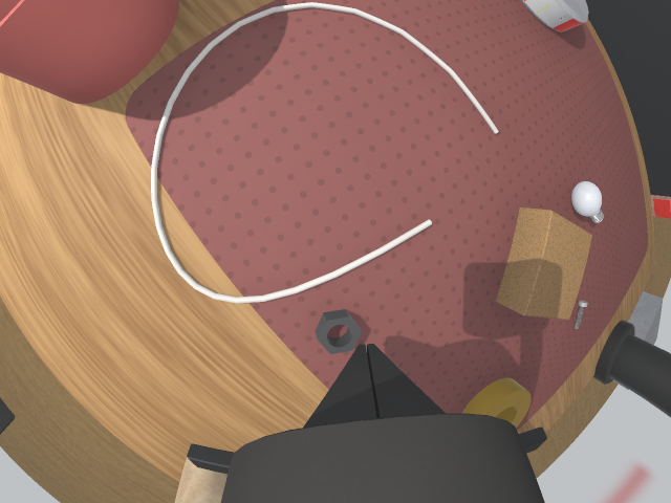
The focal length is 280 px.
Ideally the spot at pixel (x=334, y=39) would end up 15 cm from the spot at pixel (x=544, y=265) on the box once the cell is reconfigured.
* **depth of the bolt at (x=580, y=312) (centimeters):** 18
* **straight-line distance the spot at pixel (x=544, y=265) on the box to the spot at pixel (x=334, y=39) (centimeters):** 16.8
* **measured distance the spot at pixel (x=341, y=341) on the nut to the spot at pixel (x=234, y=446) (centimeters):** 11
